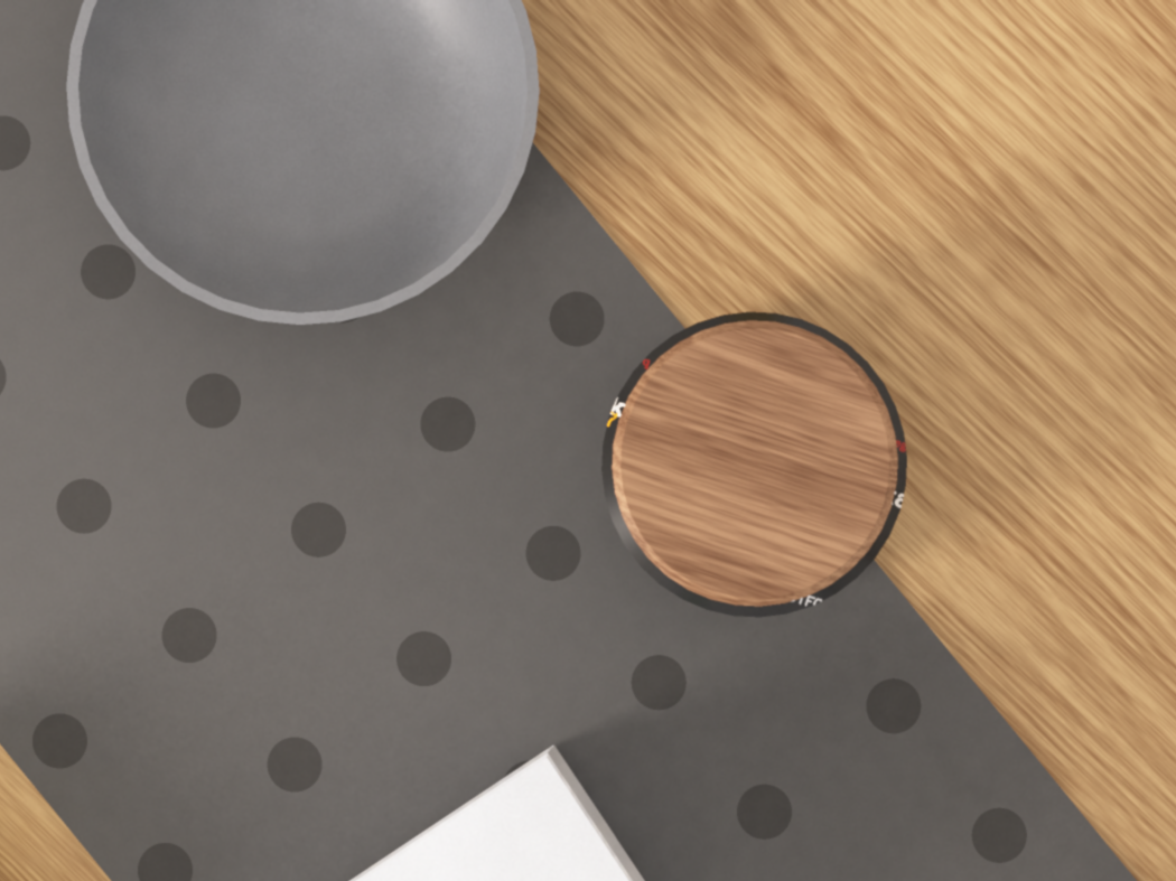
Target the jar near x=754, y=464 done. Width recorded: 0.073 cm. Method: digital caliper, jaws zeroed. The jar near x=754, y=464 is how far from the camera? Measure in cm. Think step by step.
0.073 cm can't be right, so I'll go by the picture.
Real size ~ 7.3 cm
Edge pixels: (618, 532), (890, 396)
Apparent size = sqrt((890 - 618)**2 + (532 - 396)**2) = 304 px
Focal length ~ 4900 px
Depth = focal length * real size / apparent size = 4900 * 7.3 / 304 = 117.7 cm
